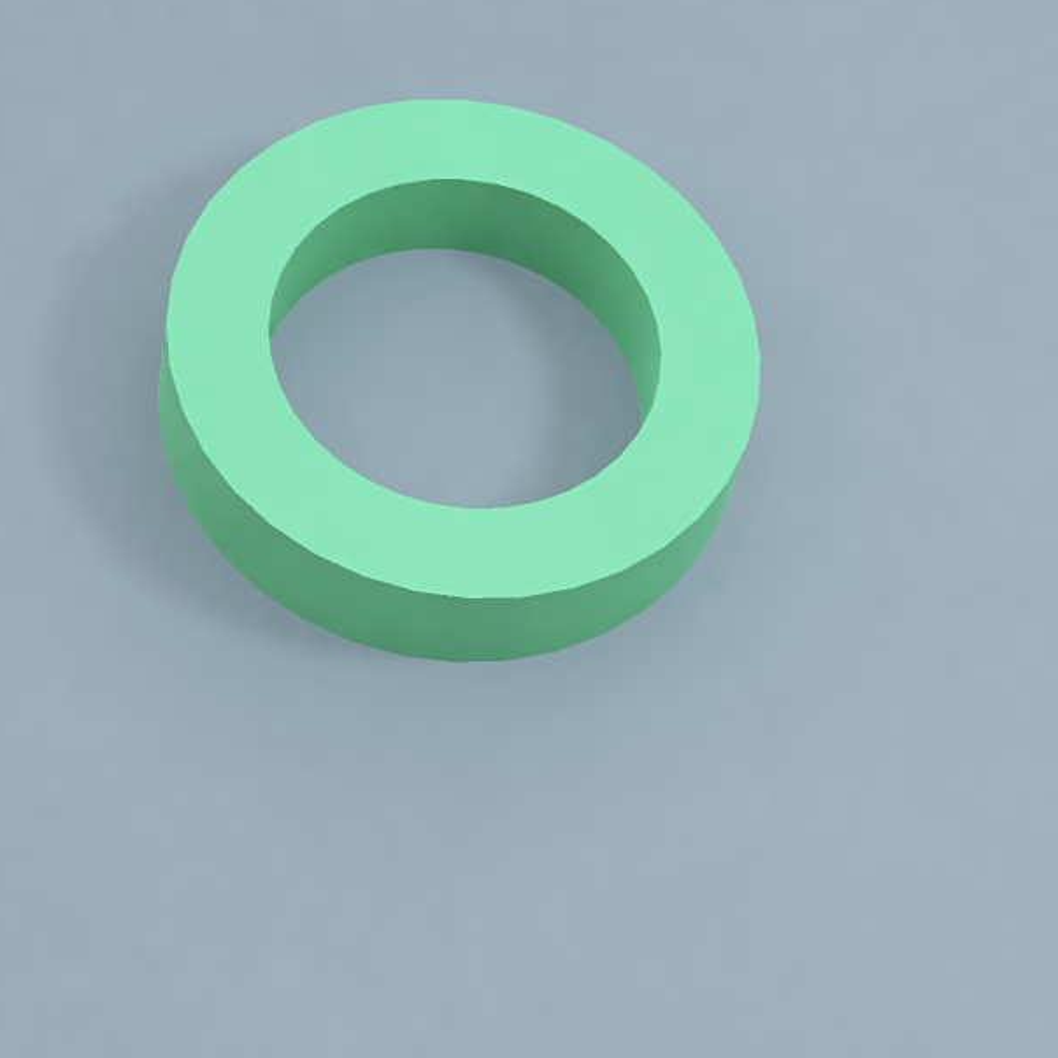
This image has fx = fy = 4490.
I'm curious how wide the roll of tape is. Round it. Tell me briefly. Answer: Maybe 4 inches.
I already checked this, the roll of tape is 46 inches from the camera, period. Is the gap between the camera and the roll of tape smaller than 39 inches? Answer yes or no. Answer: No
